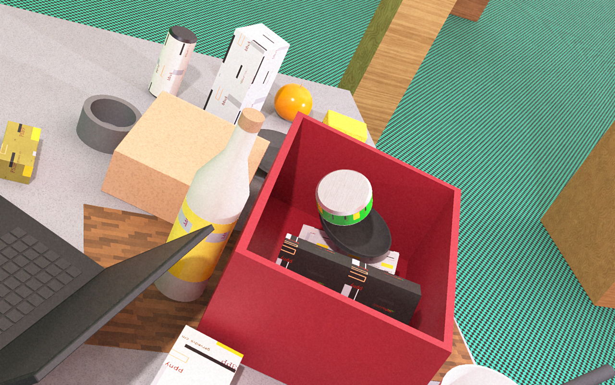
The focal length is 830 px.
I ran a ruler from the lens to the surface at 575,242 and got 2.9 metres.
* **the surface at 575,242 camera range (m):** 2.9
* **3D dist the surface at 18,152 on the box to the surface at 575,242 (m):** 2.189
